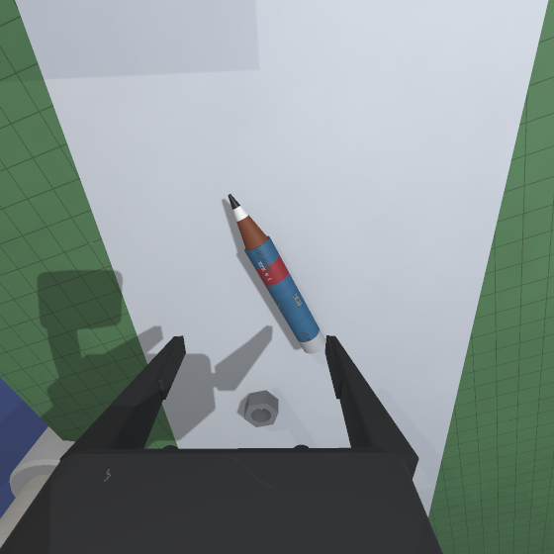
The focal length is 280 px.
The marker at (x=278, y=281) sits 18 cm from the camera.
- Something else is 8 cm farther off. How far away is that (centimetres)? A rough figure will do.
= 26
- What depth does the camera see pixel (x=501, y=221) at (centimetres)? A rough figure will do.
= 19
